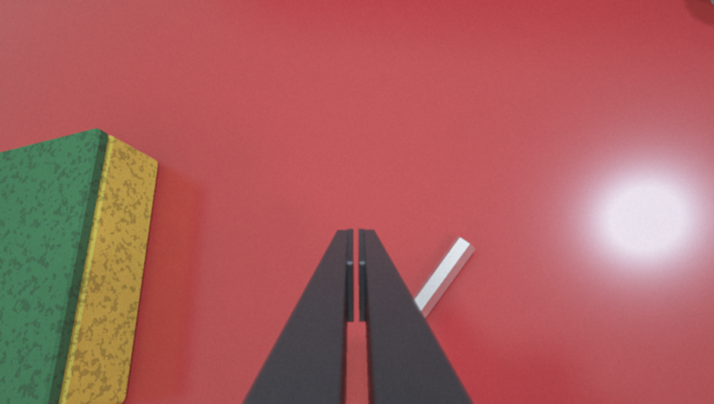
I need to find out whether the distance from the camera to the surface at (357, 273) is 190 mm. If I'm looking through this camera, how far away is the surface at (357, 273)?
172 mm
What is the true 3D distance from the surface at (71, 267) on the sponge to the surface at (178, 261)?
42 mm
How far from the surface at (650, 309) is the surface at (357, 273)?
97 mm
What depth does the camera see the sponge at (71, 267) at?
172 mm
